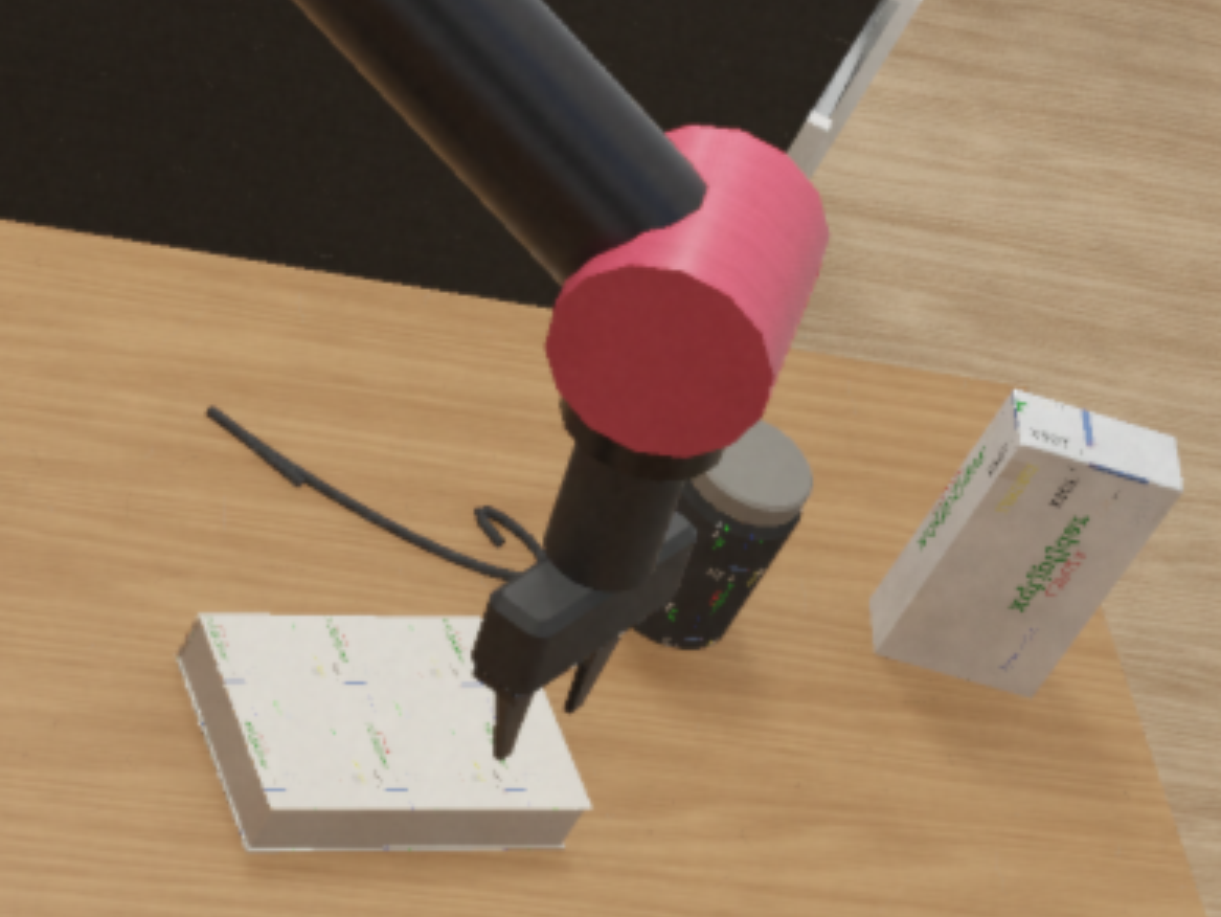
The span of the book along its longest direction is 0.18 meters.
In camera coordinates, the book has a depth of 2.51 meters.
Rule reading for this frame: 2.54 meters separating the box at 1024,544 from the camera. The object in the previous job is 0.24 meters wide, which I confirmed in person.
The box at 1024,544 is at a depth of 2.54 meters.
